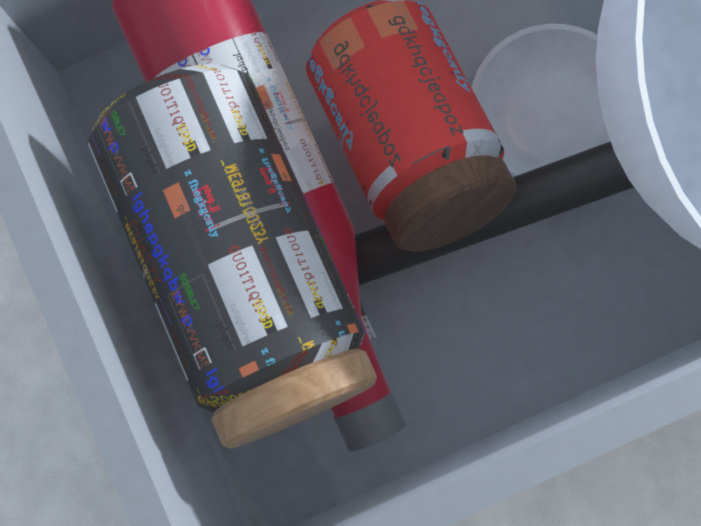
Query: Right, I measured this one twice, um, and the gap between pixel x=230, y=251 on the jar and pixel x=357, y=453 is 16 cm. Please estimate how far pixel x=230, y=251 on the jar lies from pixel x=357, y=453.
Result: 16 cm
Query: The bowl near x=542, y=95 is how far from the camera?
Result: That's 49.7 cm.
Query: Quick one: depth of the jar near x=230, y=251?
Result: It's 34.6 cm away.
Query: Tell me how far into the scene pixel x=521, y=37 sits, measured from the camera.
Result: The depth is 48.8 cm.
